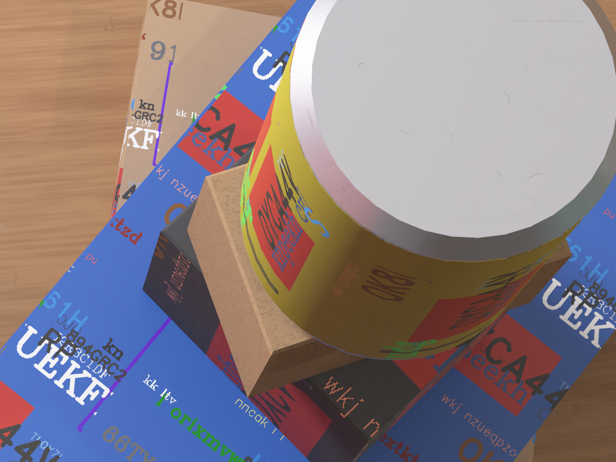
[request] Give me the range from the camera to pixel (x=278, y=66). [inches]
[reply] Approximately 33.7 inches.
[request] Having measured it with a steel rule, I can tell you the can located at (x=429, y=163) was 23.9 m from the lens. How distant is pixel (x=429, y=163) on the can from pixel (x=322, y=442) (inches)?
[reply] Approximately 8.1 inches.
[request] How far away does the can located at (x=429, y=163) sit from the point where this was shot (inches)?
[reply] It looks closer to 23.9 inches, so I'd double-check that 23.9 m.
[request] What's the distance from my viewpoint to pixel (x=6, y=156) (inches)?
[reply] 35 inches.
